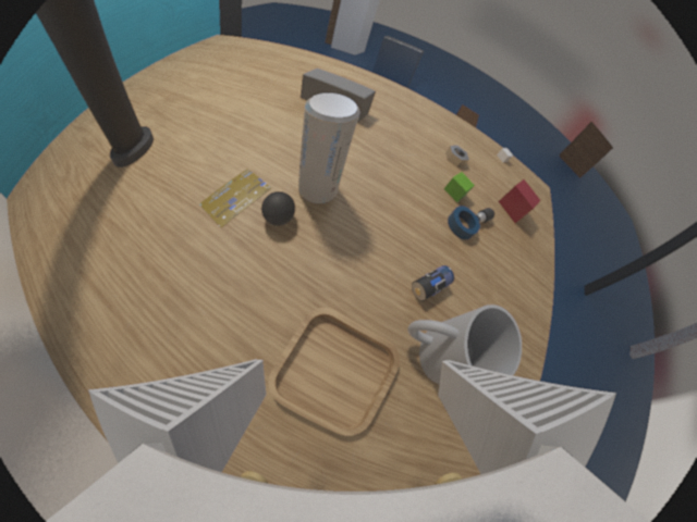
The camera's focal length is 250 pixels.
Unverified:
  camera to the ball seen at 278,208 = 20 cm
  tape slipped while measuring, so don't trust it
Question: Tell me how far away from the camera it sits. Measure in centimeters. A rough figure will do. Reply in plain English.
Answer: The distance from the camera to the ball seen at 278,208 is 26 cm.

